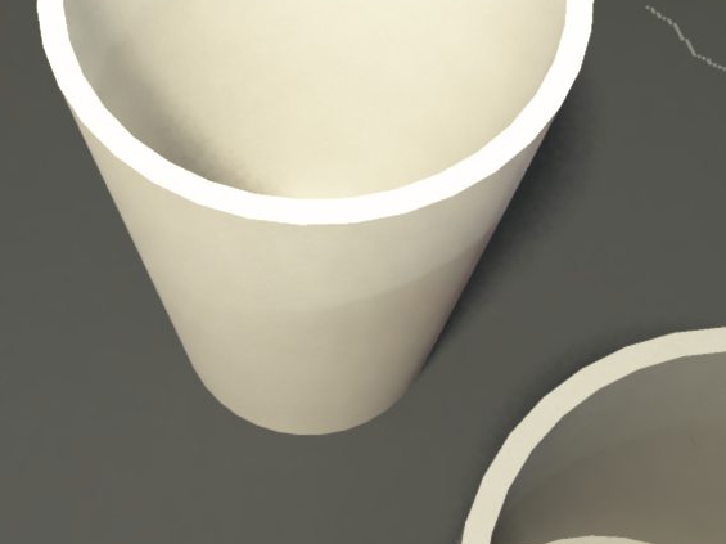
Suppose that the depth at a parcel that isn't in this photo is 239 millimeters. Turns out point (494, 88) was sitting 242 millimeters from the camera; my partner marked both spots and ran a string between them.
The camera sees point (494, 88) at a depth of 242 millimeters.
